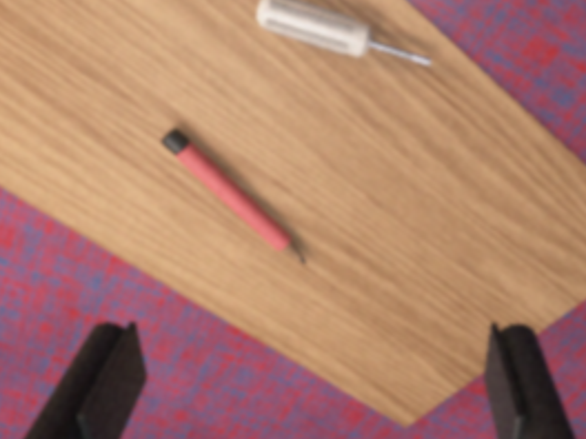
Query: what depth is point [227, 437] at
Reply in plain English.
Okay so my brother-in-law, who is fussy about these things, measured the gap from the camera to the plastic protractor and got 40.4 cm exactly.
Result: It's 50 cm away.
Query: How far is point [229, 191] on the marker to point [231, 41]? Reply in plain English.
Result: Somewhere around 8.7 cm.
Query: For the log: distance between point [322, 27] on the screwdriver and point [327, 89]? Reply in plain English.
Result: It's about 4.3 cm.
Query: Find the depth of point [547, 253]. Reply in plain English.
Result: 35.9 cm.
